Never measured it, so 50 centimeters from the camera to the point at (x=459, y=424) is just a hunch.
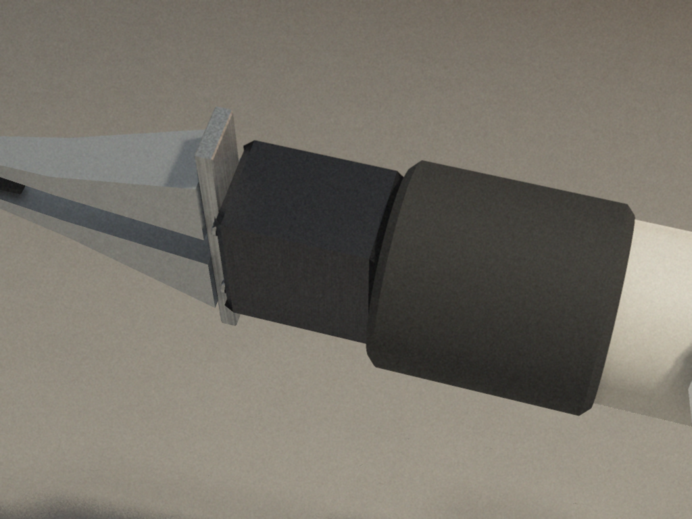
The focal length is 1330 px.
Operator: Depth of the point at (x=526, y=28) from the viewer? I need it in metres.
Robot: 2.27
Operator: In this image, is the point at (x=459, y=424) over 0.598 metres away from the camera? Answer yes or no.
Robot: yes
